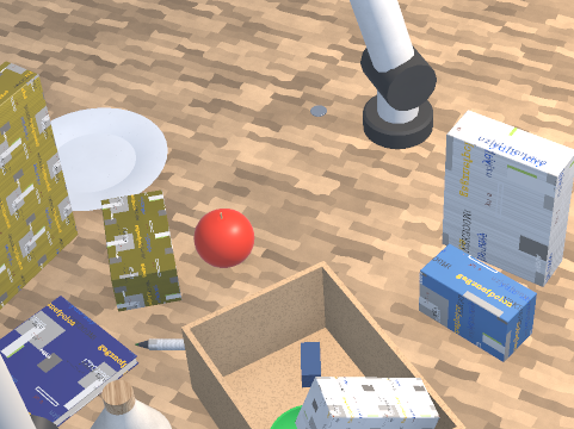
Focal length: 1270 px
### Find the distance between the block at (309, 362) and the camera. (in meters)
1.59

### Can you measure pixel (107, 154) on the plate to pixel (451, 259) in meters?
0.58

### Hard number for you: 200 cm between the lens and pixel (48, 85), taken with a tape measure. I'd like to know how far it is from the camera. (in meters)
2

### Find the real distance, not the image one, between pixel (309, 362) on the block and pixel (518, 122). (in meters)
0.55

